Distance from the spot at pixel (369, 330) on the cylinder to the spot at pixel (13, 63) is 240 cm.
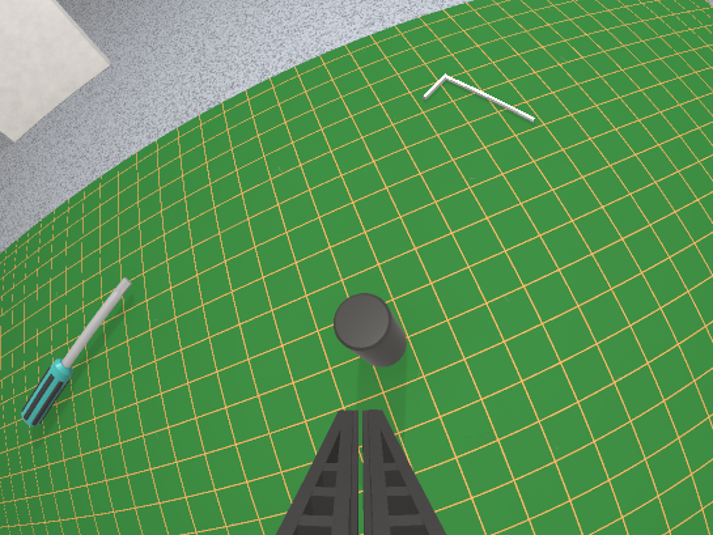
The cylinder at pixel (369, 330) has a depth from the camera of 16 cm.
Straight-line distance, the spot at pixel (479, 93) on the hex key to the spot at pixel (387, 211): 10 cm.
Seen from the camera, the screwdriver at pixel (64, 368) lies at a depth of 23 cm.
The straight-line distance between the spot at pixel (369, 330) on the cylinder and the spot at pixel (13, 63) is 240 cm.
